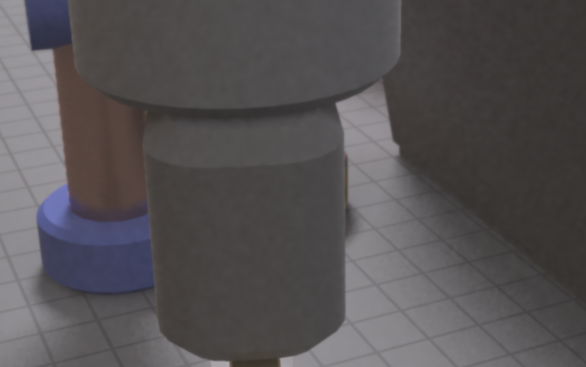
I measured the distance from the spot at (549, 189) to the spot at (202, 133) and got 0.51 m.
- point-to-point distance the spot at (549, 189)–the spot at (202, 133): 0.51 m
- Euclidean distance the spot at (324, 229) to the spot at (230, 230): 0.02 m
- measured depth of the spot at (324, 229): 0.27 m
